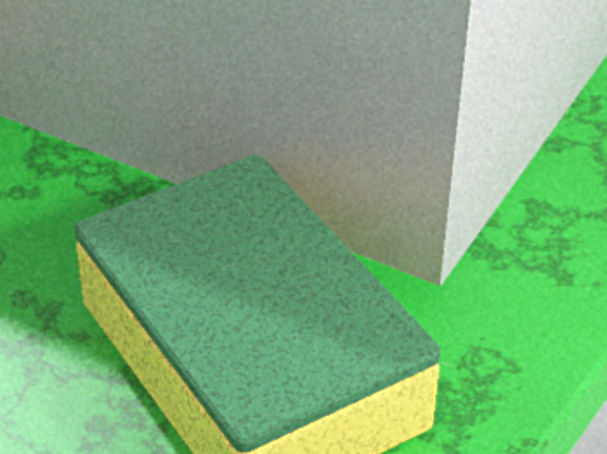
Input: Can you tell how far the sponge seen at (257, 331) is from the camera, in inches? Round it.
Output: 16
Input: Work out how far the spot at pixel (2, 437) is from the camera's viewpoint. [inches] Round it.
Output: 17
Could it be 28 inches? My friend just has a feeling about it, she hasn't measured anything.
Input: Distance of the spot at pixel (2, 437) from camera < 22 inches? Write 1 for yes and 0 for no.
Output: 1
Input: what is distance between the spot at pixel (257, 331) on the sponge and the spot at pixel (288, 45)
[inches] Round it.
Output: 4
